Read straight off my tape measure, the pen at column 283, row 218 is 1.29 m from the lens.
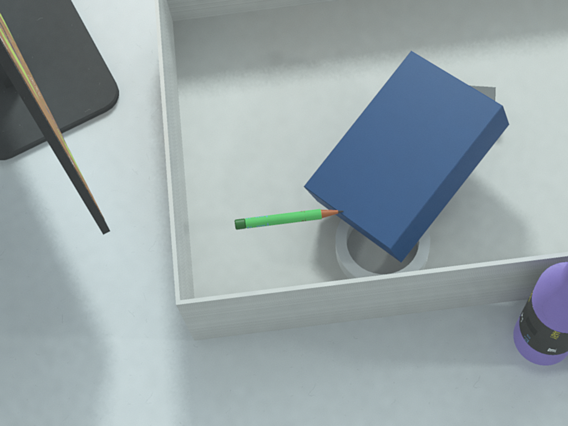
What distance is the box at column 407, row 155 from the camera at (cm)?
approx. 129.3 centimeters
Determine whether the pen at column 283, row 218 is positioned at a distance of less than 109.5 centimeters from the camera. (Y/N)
N
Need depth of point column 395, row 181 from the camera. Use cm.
approx. 128.7 centimeters
